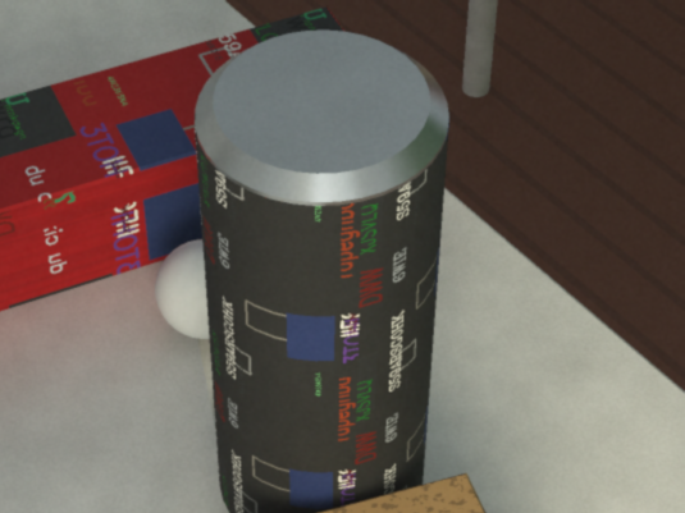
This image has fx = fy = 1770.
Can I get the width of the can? 5.1 centimetres
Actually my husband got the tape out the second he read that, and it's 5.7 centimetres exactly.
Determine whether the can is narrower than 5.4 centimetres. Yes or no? No
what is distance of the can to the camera 40.8 centimetres
